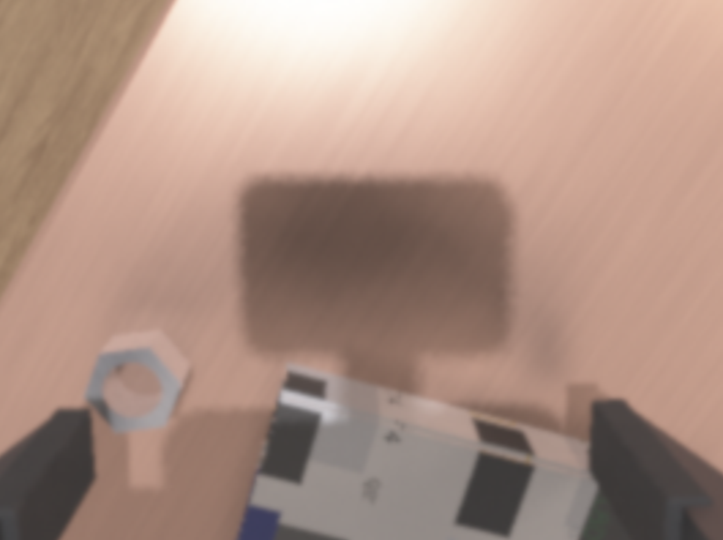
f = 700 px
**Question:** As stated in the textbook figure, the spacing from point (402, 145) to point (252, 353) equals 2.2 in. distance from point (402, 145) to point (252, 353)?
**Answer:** 2.2 in

